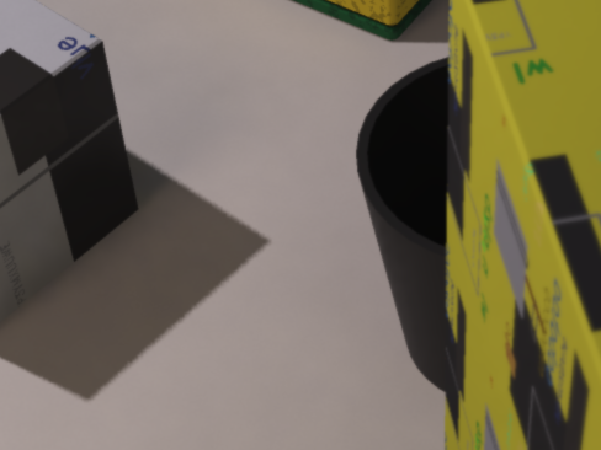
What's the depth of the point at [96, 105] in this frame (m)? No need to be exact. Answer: 0.49 m
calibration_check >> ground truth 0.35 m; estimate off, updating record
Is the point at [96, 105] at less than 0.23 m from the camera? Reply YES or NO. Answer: NO
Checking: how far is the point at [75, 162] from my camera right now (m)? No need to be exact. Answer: 0.35 m
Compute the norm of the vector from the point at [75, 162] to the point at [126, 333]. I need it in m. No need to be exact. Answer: 0.04 m
